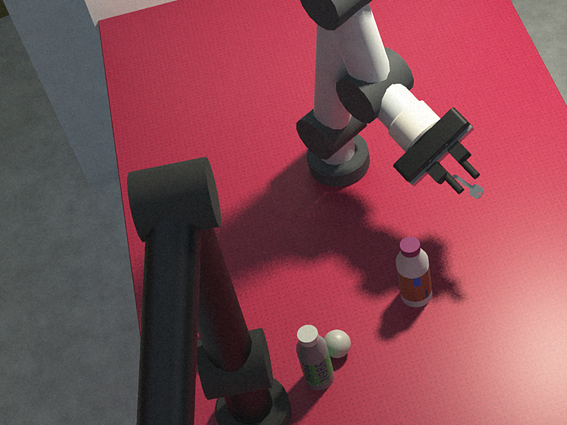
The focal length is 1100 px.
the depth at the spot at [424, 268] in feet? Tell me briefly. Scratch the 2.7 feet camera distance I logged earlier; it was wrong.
The spot at [424, 268] sits about 5.4 feet away.
